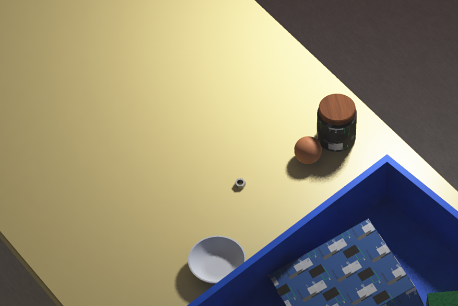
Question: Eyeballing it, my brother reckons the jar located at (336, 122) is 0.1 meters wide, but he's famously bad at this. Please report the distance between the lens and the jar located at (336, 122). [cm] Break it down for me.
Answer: Real span ≈ 7.9 cm
Opposite edges: (317, 122), (356, 123)
Span in the image = √((356 - 317)² + (123 - 122)²) = 39 px
Focal length ≈ 1700 px
Distance = focal length × real span / span in the image = 1700 × 7.9 / 39 = 344.4 cm
